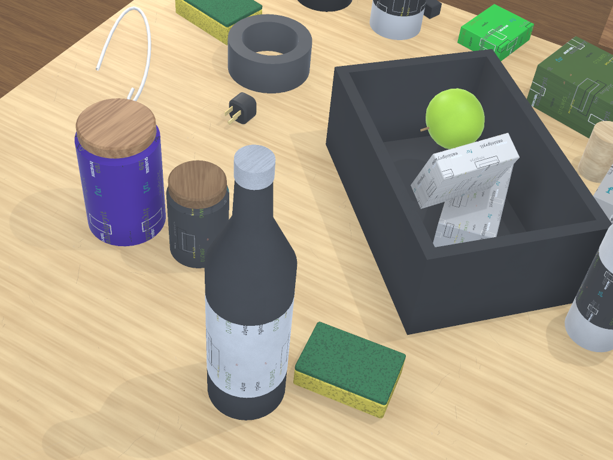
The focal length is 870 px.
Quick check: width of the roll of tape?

4.3 inches

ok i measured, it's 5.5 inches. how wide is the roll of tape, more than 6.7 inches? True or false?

False

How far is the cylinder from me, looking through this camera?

53.5 inches

